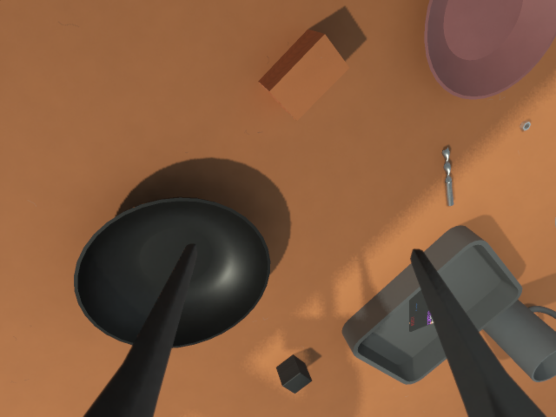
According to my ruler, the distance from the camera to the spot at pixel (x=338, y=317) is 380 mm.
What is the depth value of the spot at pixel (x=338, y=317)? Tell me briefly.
Depth: 380 mm.
